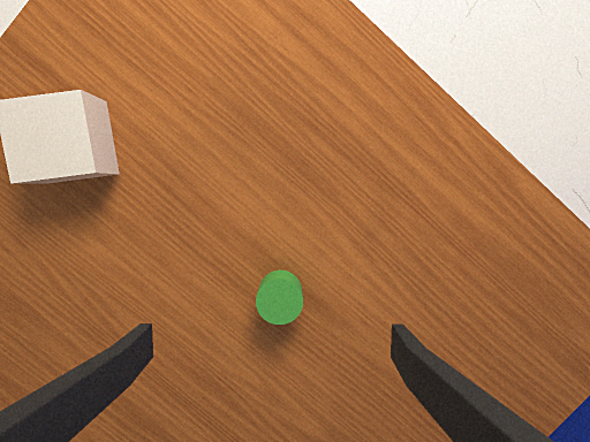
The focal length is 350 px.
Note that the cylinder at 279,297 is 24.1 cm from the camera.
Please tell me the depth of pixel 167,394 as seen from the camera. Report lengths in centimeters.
Around 27.3 cm.
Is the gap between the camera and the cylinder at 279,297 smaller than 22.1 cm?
No.
